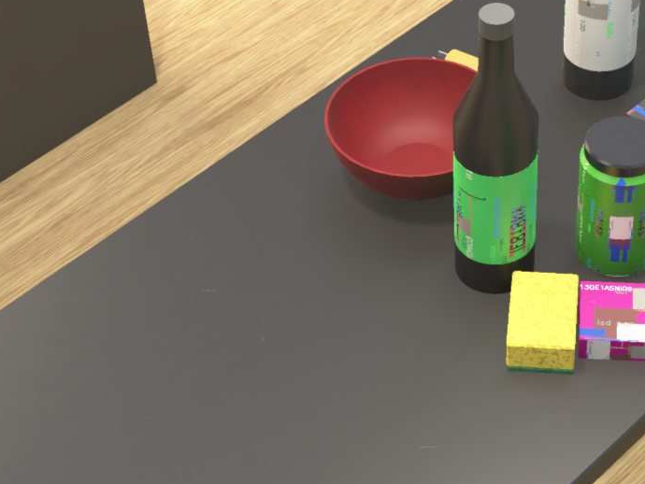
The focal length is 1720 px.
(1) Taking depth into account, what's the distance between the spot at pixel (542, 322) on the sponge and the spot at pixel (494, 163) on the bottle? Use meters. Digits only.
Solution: 0.15
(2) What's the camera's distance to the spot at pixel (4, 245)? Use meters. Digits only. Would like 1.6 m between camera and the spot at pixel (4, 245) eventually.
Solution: 3
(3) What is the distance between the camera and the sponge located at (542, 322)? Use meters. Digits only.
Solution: 1.54
